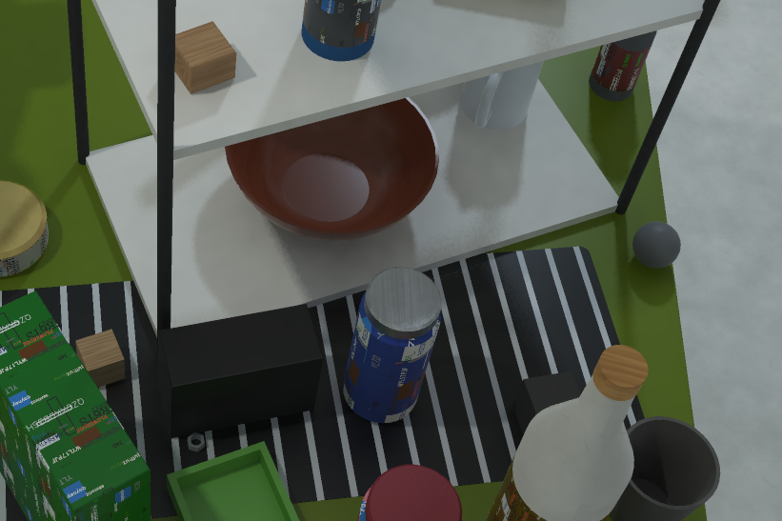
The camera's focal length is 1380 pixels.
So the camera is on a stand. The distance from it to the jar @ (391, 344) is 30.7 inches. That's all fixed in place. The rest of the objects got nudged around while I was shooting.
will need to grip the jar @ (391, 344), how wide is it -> 1.8 inches wide.
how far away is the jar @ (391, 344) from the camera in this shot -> That's 30.7 inches.
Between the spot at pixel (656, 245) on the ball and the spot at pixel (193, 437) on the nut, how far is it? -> It comes to 13.2 inches.
